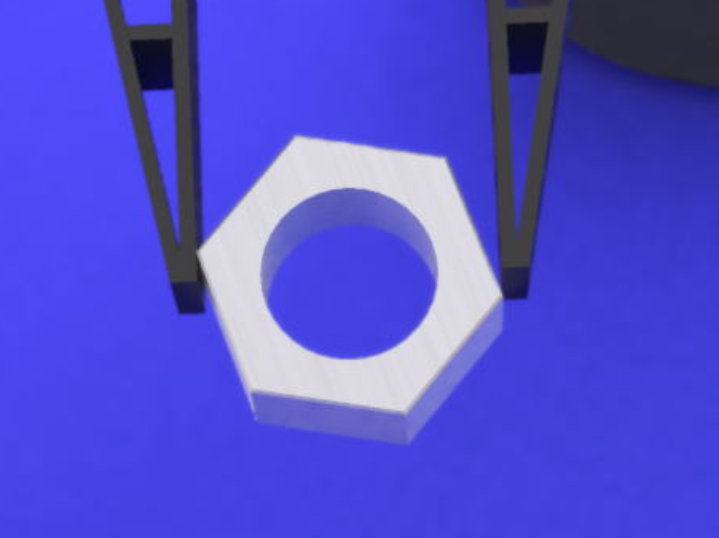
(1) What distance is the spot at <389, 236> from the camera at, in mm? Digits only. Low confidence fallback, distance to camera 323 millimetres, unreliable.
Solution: 687
